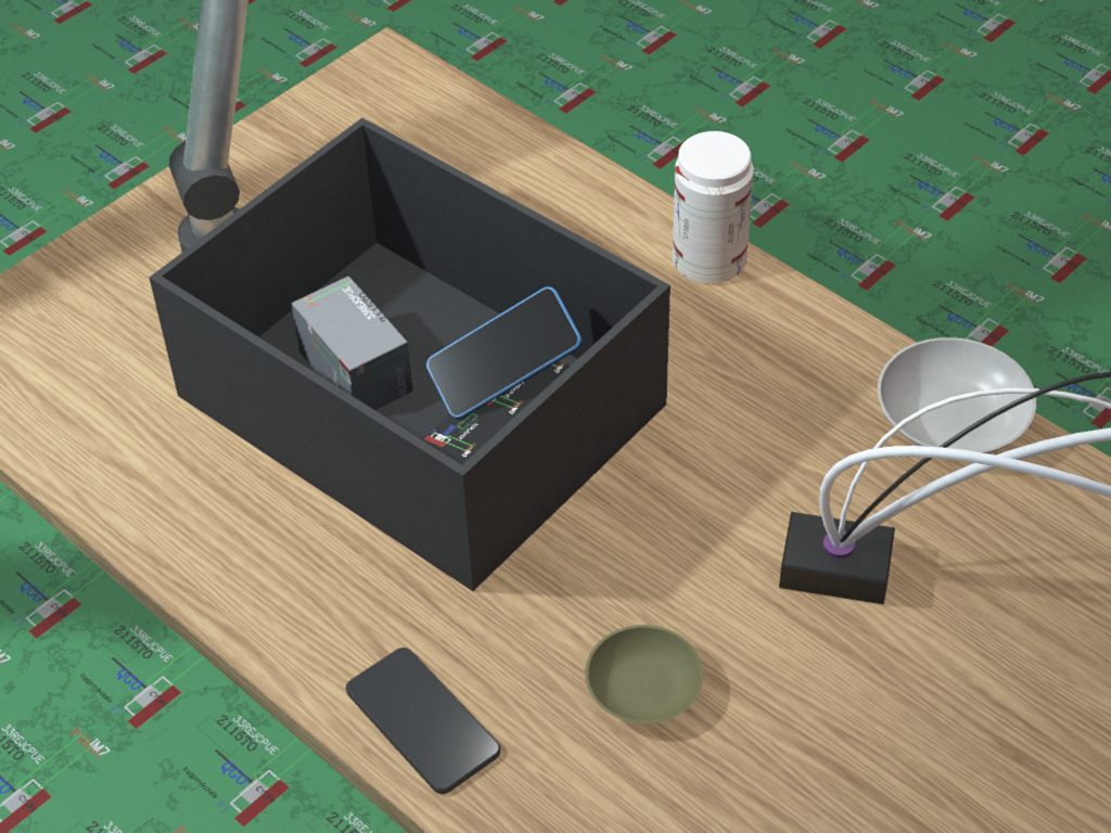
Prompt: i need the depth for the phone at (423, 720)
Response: Close to 1.76 m.

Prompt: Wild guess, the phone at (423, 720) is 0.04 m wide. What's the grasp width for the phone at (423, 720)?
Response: Around 0.07 m across.

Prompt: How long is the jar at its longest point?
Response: It's 0.16 m long.

